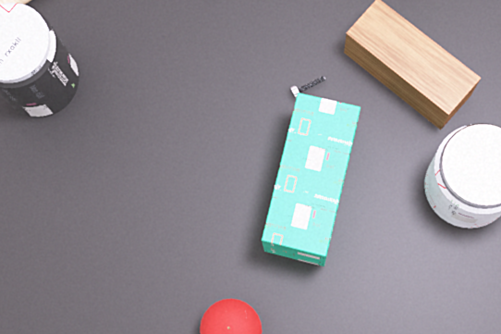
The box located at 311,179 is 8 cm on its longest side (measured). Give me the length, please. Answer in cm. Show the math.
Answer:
Actual span: about 8.0 cm (given)
Answer: 8.0 cm
